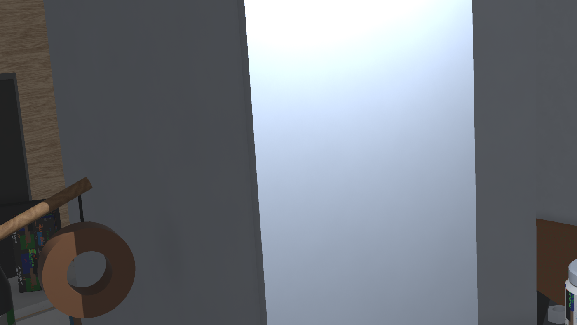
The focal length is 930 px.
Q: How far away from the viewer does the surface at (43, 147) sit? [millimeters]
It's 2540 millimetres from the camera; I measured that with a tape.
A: 2540 millimetres
